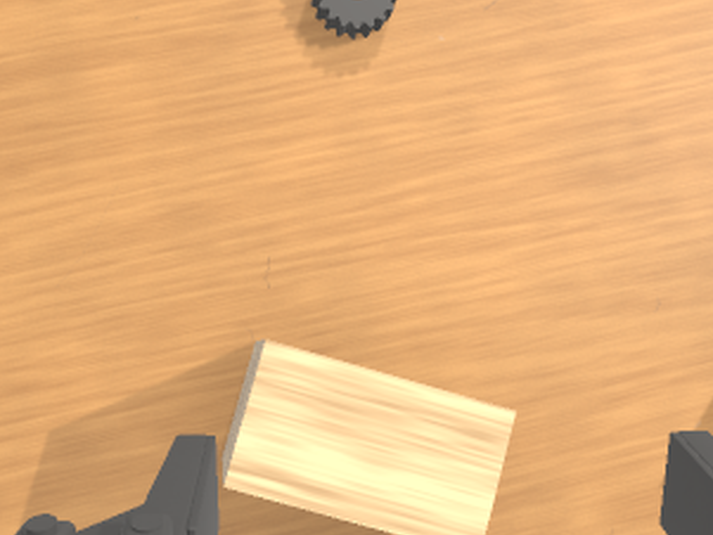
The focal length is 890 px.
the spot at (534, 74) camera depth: 29.3 centimeters
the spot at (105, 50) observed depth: 27.1 centimeters
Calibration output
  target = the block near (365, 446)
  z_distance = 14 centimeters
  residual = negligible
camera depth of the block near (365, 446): 14 centimeters
